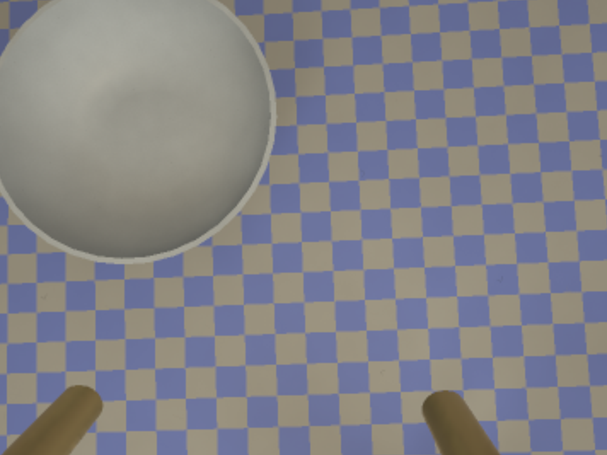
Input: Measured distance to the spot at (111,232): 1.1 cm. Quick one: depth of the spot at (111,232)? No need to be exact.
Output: 1.1 cm can't be right. It looks like about 24 cm.
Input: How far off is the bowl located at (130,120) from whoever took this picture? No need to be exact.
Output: 27 cm.
